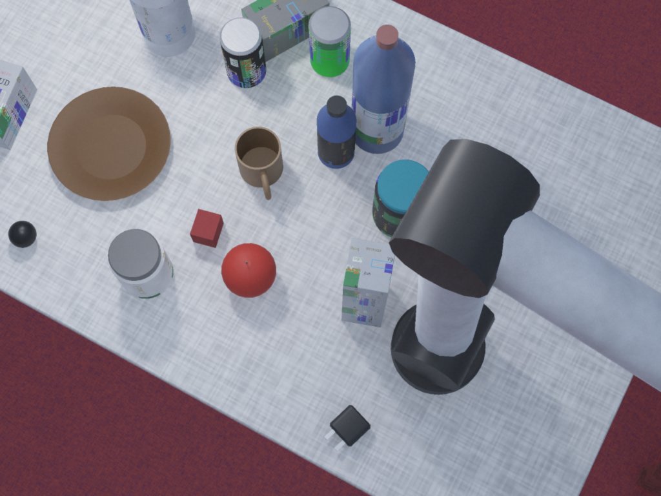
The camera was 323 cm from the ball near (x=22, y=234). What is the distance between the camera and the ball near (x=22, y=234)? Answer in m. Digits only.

3.23

